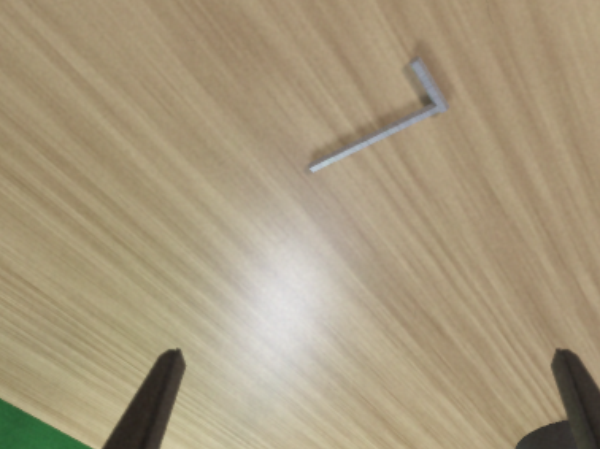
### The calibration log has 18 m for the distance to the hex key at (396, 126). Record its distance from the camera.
About 18 centimetres, going by the photo. Is 18 m a typo?

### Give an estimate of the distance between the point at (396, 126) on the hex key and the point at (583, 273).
11.6 centimetres

